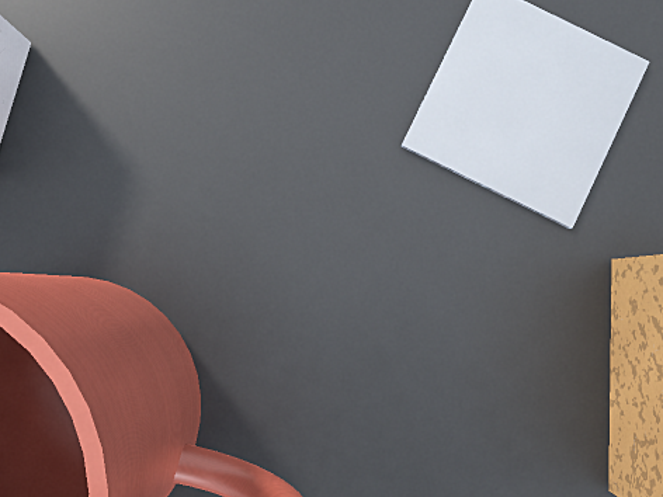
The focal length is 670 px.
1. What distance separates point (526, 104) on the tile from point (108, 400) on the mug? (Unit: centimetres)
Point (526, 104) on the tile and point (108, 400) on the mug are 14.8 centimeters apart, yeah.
14.8
